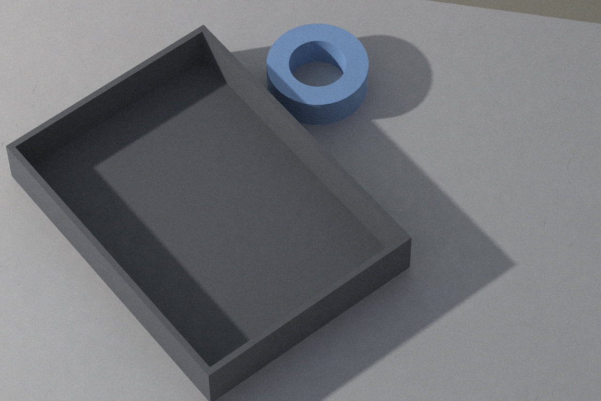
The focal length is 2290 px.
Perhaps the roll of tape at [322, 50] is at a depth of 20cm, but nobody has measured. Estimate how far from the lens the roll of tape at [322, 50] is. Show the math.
Real size ≈ 5.6 cm
Edges: (266, 74), (367, 74)
Size in the image = 367 - 266 = 101 px
Depth = focal length · real size / size in the image = 2290 · 5.6 / 101 = 127.0 cm
